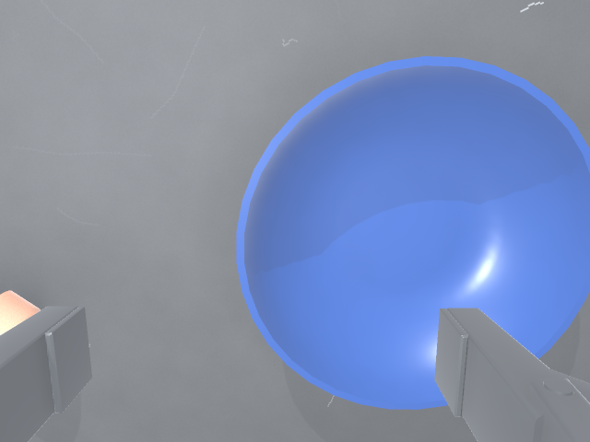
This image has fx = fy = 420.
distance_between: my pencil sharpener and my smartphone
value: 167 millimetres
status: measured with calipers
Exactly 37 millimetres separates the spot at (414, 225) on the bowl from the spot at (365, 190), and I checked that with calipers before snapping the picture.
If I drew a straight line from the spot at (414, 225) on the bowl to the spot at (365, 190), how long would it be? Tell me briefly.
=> That's given as 37 millimetres.
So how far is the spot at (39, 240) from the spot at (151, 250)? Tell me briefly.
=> 68 millimetres
